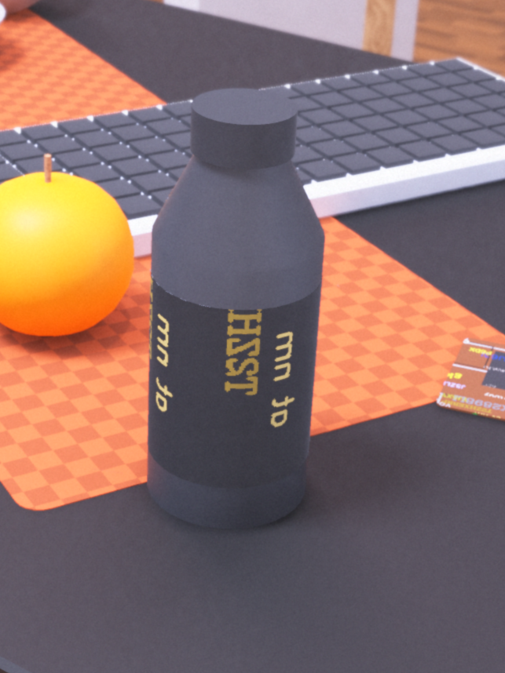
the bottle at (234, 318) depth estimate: 16.4 inches
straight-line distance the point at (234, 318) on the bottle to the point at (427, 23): 123.7 inches
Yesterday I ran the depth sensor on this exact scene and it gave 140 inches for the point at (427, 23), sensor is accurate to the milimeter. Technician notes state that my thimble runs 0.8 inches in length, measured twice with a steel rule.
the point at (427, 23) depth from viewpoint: 140 inches
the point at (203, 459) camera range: 17.9 inches
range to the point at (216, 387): 17.4 inches
